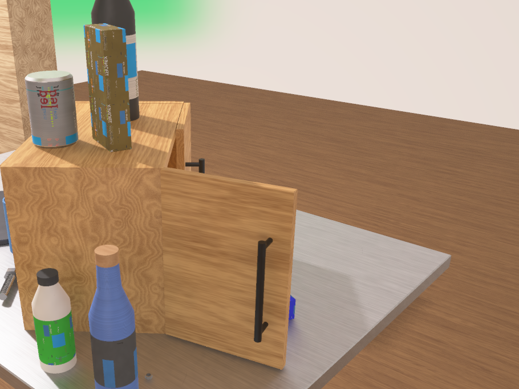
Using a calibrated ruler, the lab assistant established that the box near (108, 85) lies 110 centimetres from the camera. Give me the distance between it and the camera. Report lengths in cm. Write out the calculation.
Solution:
Depth ≈ 110.0 cm, as given
Answer: 110.0 cm
